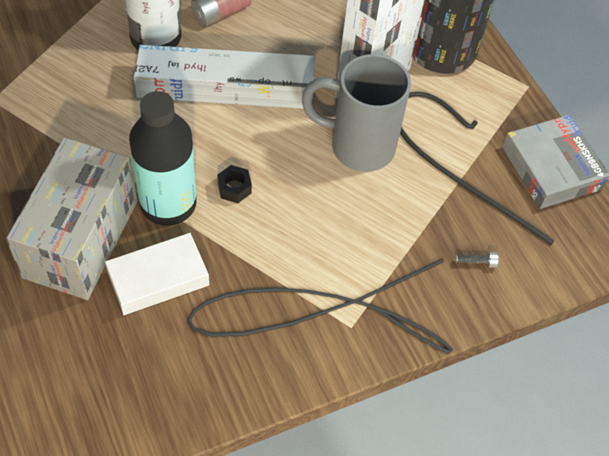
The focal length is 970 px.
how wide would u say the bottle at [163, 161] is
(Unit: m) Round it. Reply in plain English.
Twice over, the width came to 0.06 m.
The physical width of the bottle at [163, 161] comes out to 0.06 m.
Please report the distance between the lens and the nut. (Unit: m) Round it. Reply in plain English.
The camera is separated from the nut by 1.07 m.
